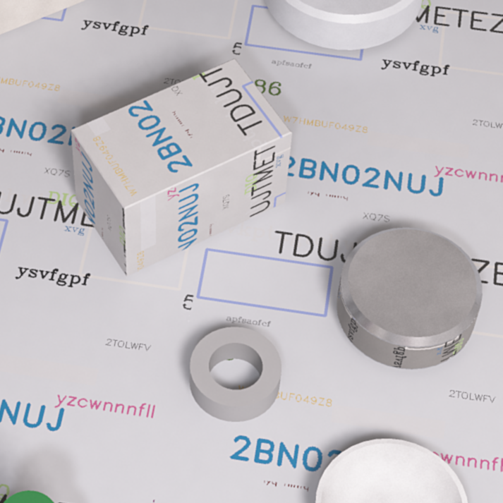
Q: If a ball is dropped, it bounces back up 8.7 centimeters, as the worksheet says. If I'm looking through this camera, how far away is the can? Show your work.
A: True size: about 8.3 cm
Endpoints: (340, 283), (477, 313)
Apparent size = sqrt((477 - 340)^2 + (313 - 283)^2) = 140 px
Focal length: about 1650 px
Depth = focal length * true size / apparent size = 1650 * 8.3 / 140 = 97.8 cm
